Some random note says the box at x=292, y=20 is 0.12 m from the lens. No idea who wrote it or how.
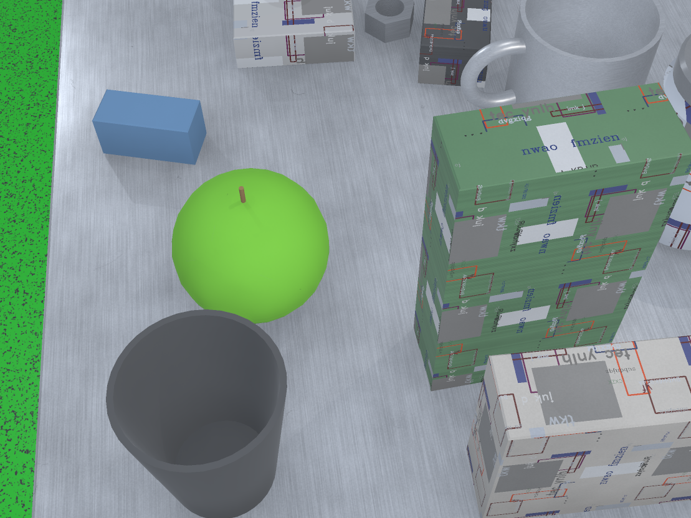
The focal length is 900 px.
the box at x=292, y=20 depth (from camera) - 0.6 m
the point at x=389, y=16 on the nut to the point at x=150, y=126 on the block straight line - 0.2 m
